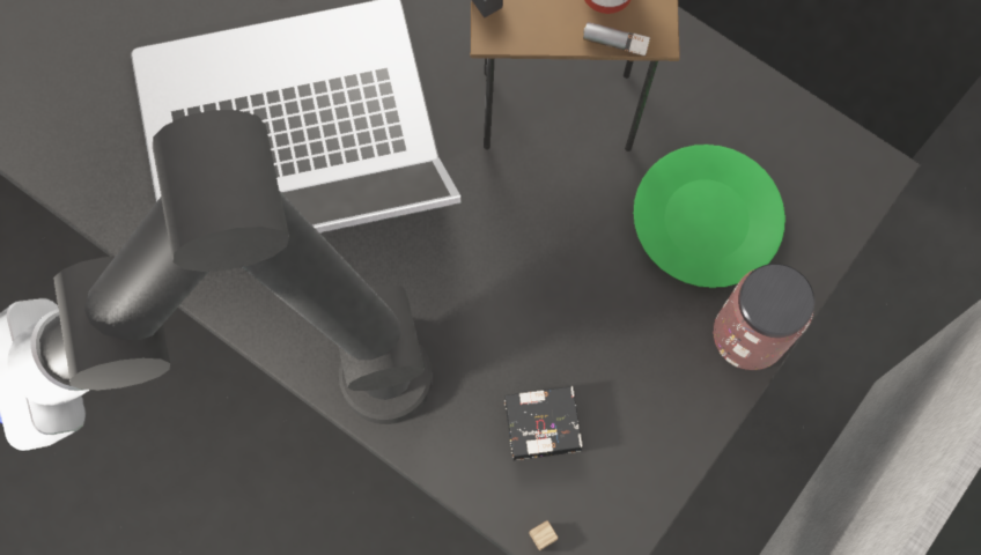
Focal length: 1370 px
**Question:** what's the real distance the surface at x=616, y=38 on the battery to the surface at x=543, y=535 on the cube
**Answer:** 1.8 ft.

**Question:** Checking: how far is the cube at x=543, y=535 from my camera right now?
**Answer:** 4.9 ft.

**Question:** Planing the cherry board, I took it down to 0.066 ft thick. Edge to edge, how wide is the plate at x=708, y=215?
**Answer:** 0.6 ft.

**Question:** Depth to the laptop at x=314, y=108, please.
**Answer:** 5.4 ft.

